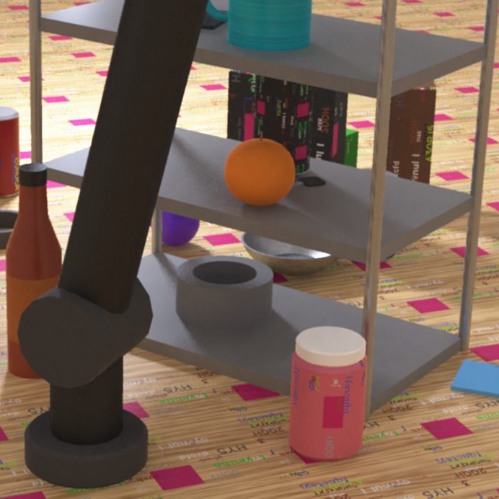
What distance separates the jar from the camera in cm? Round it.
155 cm
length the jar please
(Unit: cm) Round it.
13 cm
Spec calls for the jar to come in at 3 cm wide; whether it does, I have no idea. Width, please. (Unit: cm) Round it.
7 cm
